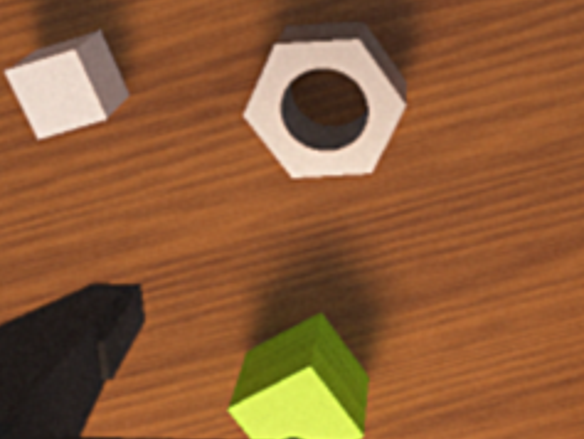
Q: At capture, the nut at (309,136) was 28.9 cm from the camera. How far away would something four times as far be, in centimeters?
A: Going by the figure you gave, it's 115.6 cm.
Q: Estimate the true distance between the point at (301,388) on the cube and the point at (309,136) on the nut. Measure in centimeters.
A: It comes to 8.4 cm.
